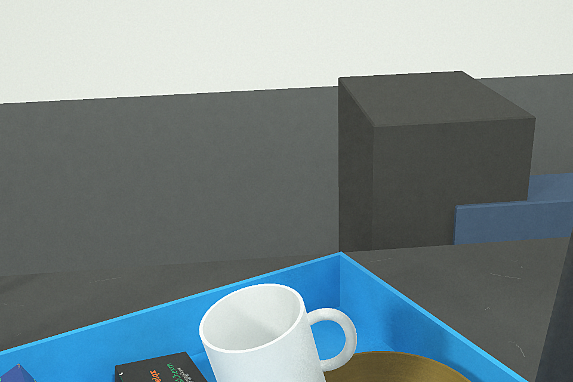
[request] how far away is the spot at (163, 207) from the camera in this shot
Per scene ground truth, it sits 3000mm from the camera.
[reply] 3000mm.
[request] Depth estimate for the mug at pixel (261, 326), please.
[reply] 643mm.
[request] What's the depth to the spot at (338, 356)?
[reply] 610mm.
